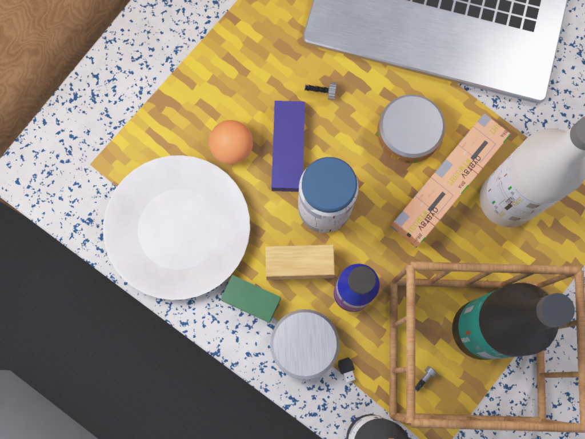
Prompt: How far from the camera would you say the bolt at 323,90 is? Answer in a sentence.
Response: The camera is 42.8 inches from the bolt at 323,90.

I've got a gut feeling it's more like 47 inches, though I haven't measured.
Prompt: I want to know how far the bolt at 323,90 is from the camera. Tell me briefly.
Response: Around 42.8 inches.

